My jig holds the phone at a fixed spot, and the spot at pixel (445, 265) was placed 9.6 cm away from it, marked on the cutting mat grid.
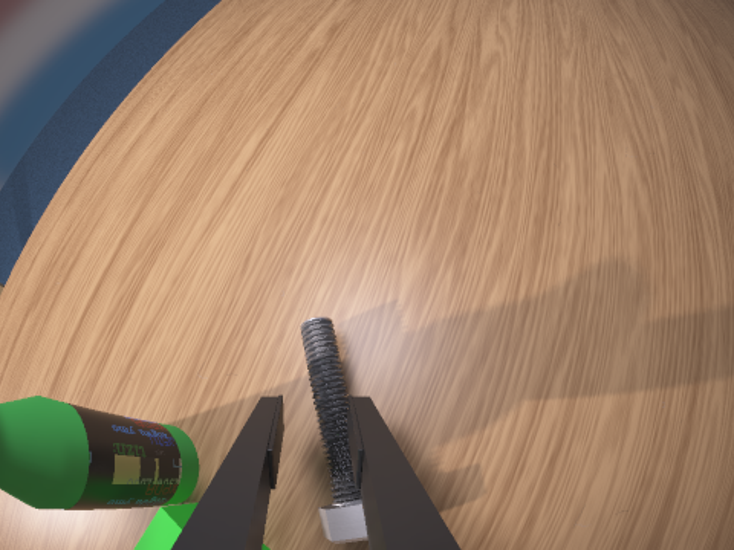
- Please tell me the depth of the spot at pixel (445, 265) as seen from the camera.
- 9.6 cm
